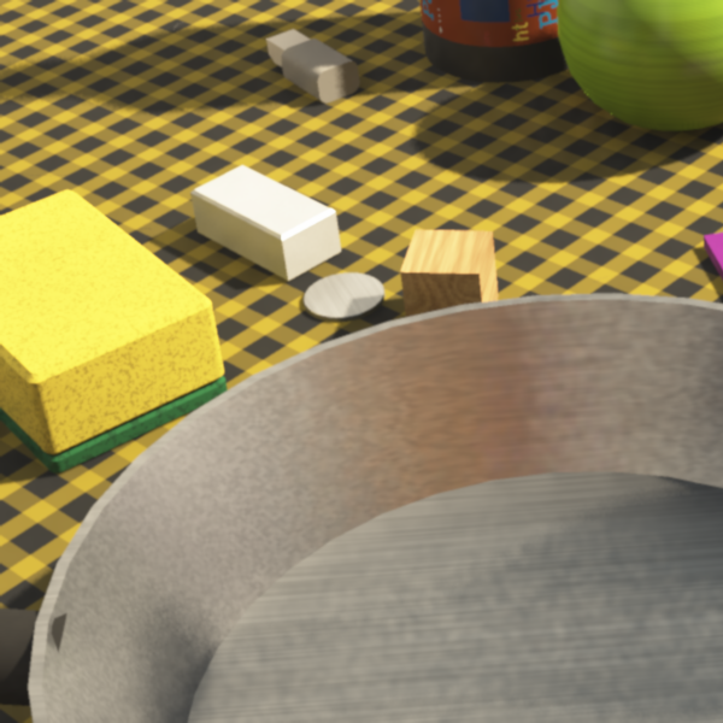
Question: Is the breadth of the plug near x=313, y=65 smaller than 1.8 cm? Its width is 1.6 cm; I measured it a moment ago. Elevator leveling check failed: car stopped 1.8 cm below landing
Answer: Yes

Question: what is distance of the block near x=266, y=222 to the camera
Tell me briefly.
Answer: Measured from the camera, the block near x=266, y=222 is 55.8 cm away.

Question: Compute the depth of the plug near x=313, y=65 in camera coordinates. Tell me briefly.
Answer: Seen from the camera, the plug near x=313, y=65 lies at a depth of 64.4 cm.

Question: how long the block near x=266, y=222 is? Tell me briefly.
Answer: The true length of the block near x=266, y=222, not its pixel size, is 4.5 cm.

